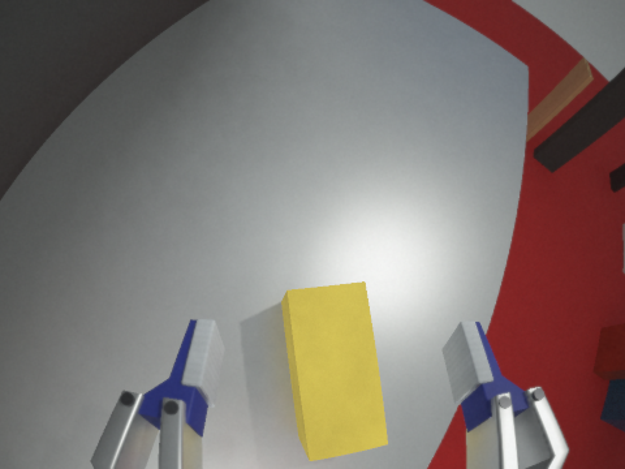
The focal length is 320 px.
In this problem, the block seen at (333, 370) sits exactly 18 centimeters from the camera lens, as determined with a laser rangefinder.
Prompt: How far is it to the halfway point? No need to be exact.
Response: 9 centimeters

